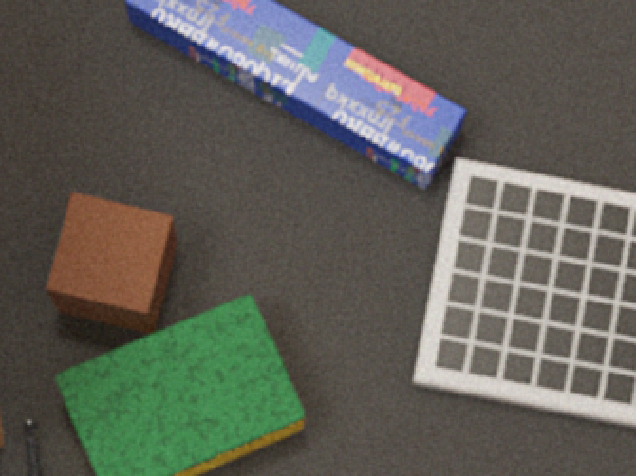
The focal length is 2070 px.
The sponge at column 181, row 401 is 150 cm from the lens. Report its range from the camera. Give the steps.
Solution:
Depth = 150.0 cm (given)
So the depth is 150.0 cm.
